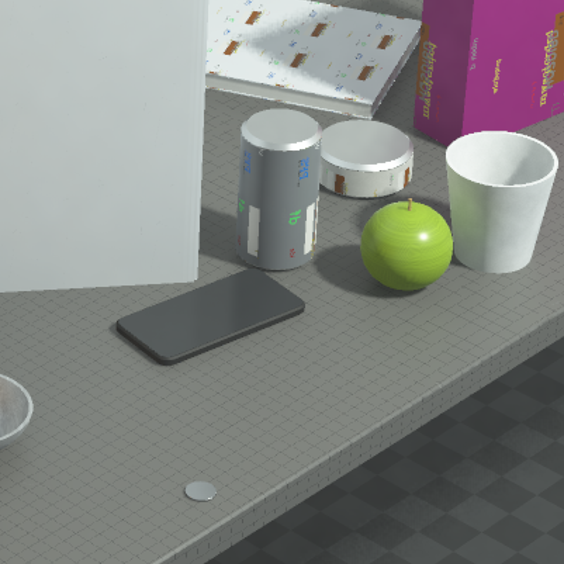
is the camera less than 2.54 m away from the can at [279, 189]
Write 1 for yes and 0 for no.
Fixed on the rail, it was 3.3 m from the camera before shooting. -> 0
